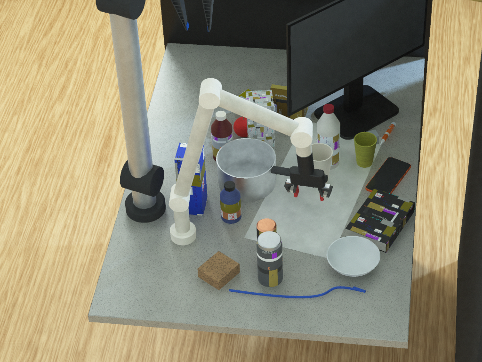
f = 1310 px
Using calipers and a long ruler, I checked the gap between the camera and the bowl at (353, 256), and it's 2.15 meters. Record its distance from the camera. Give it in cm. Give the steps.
Distance: about 215.0 cm (your figure)
There's nothing to calculate: the depth is 215.0 cm.
